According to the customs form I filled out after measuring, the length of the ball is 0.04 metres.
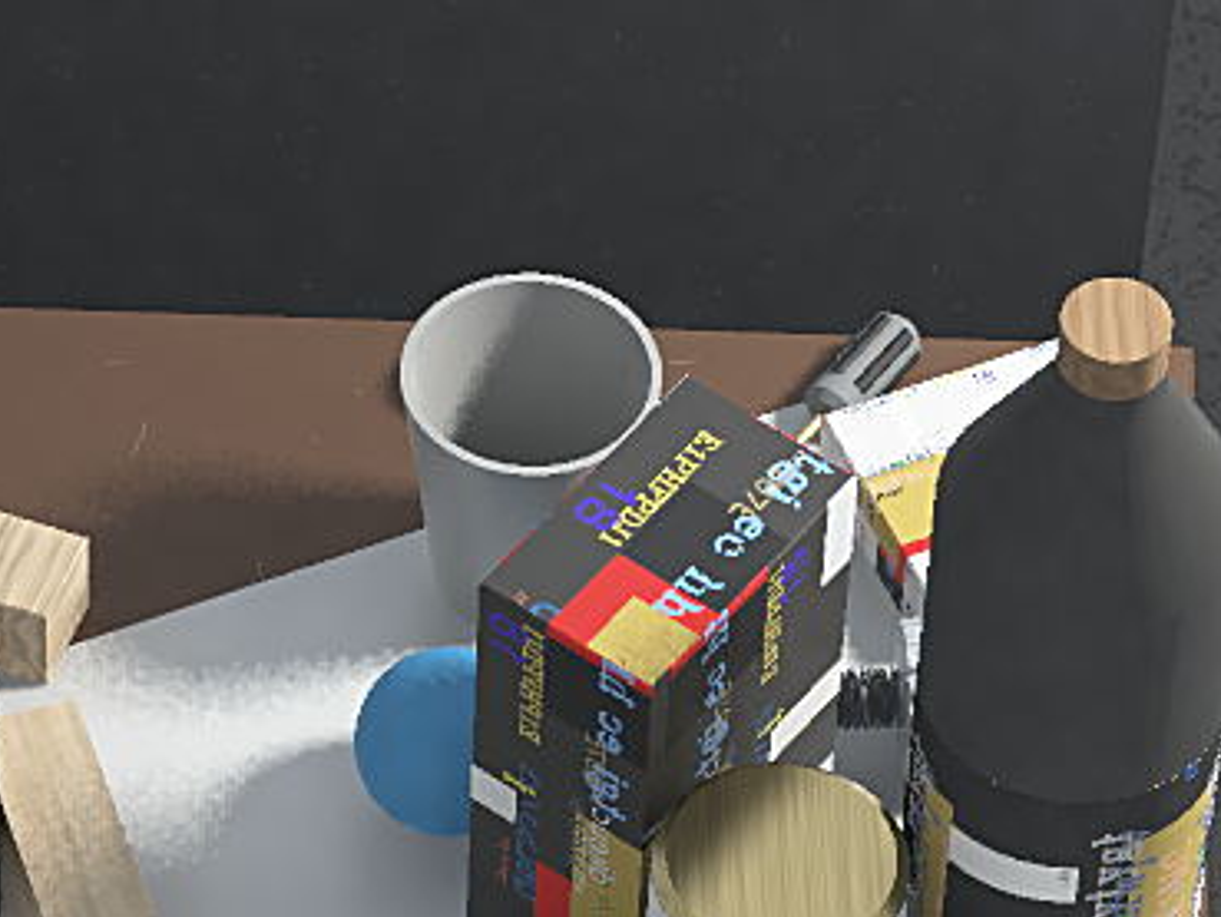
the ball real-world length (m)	0.04
